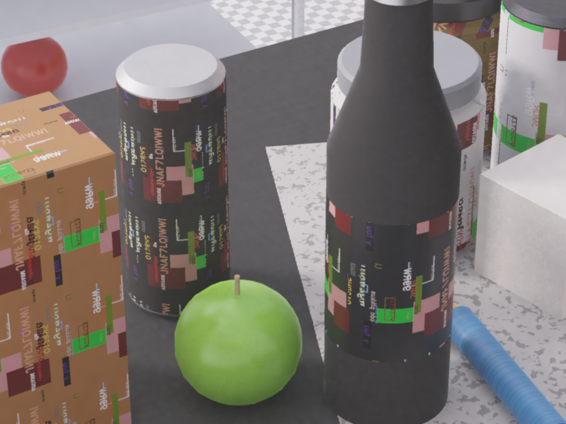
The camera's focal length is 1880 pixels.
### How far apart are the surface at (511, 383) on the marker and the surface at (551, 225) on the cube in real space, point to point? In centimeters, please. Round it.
roughly 9 cm

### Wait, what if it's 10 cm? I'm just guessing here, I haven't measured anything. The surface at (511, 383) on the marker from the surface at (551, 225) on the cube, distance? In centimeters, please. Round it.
roughly 9 cm

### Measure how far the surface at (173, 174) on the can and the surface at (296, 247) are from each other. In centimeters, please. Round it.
roughly 13 cm

